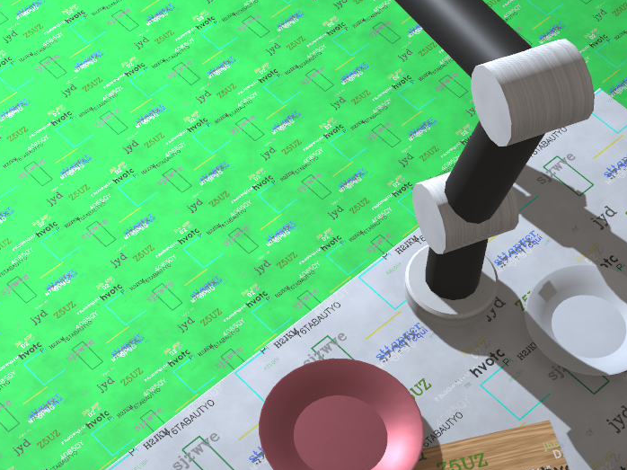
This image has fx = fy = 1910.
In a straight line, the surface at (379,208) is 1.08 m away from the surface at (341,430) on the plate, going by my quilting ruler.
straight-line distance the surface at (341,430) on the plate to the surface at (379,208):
1.08 m
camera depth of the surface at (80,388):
2.89 m
